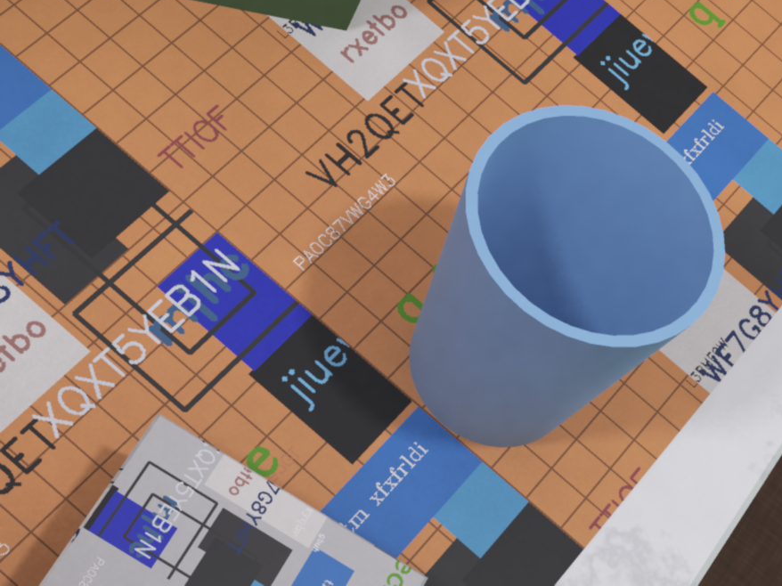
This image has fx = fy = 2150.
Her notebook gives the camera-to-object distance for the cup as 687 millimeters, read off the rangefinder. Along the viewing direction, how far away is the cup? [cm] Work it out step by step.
Depth ≈ 68.7 cm (as stated)
No estimate is needed, so the answer is 68.7 cm.
